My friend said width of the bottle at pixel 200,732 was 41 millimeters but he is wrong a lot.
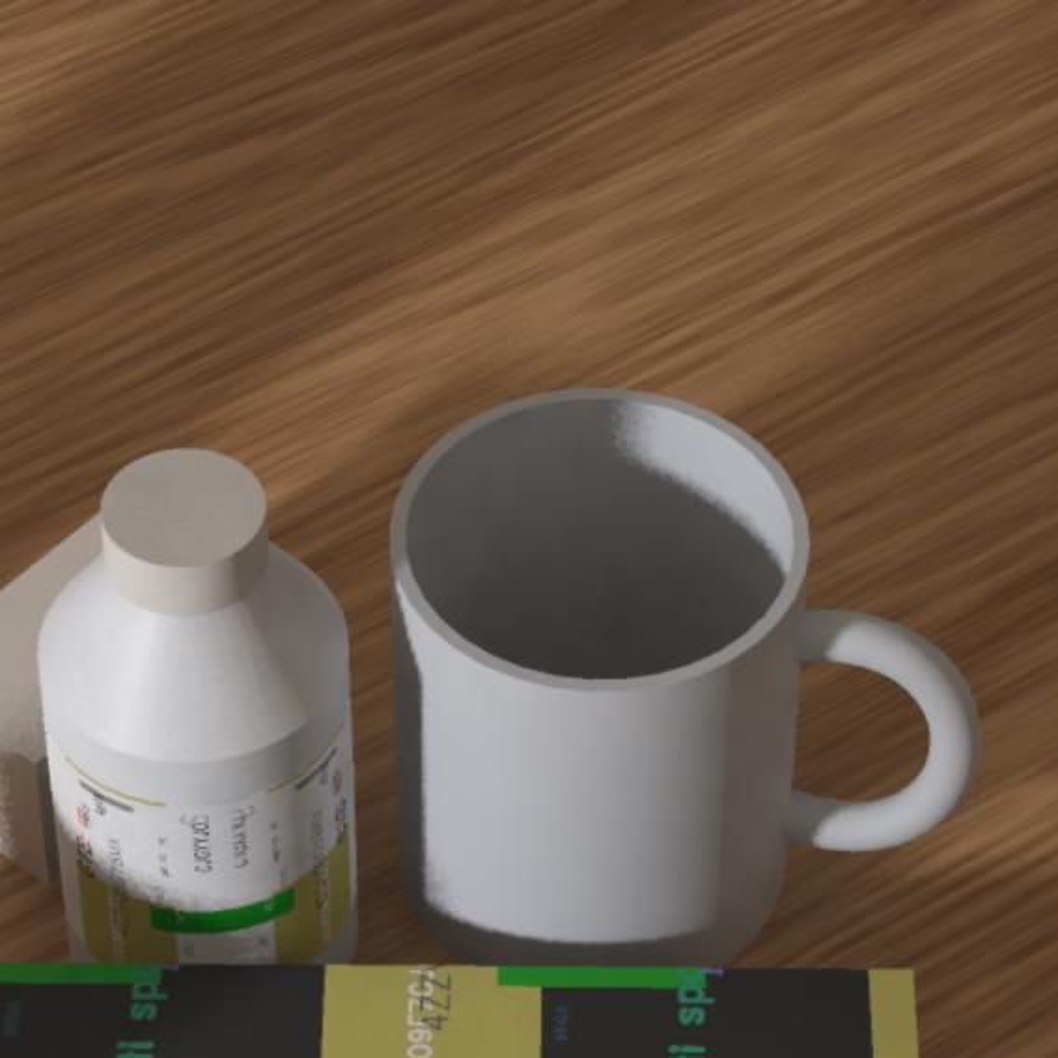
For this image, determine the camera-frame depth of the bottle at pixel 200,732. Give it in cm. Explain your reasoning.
Physical size ≈ 5.7 cm
Opposite edges: (43, 713), (349, 703)
Apparent size = √((349 − 43)² + (713 − 703)²) = 306 px
Focal length ≈ 4630 px
Distance from the camera = focal length × physical size ÷ apparent size = 4630 × 5.7 ÷ 306 = 86.2 cm
